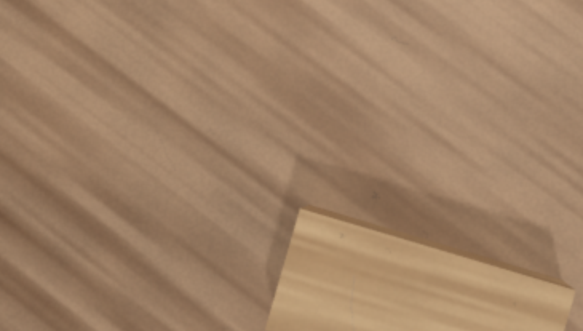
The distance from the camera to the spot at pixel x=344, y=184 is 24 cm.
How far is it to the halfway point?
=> 12 cm
